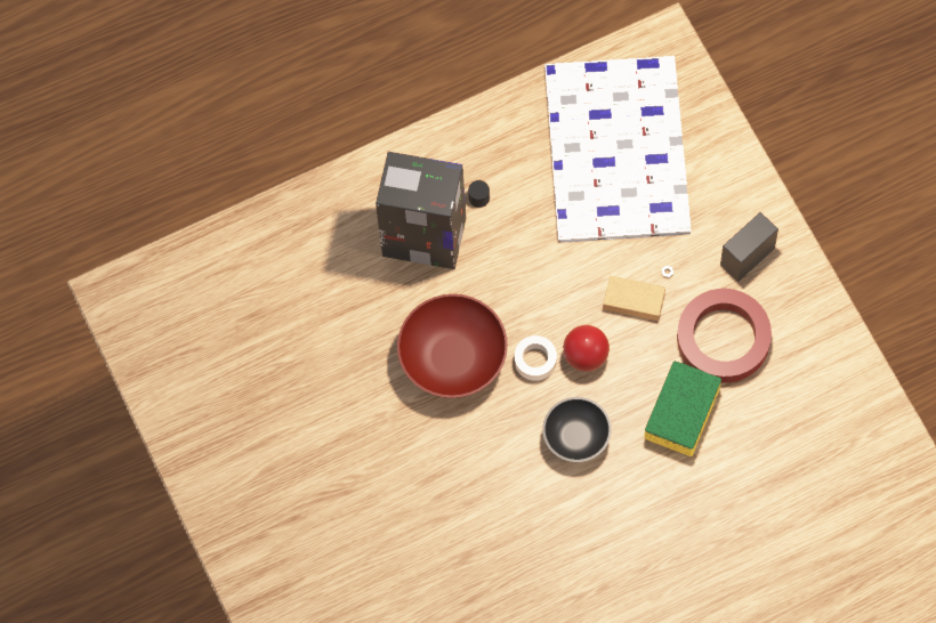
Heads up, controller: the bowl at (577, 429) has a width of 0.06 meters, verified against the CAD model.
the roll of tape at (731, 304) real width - 0.08 meters
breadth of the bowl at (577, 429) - 0.06 meters
